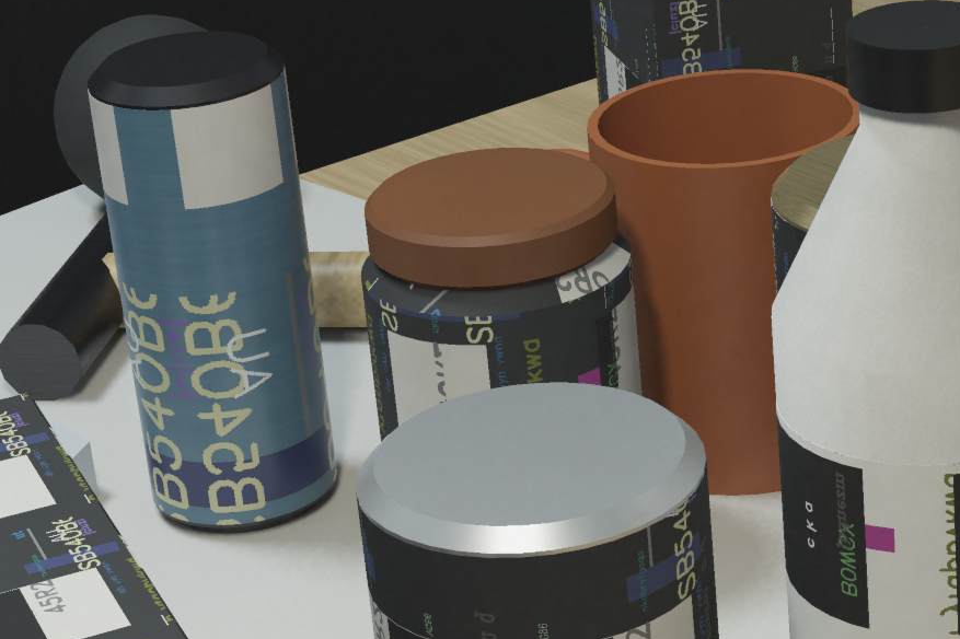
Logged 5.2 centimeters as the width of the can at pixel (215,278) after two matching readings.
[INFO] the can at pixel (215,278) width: 5.2 centimeters
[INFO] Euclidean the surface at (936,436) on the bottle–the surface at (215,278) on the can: 27.9 centimeters
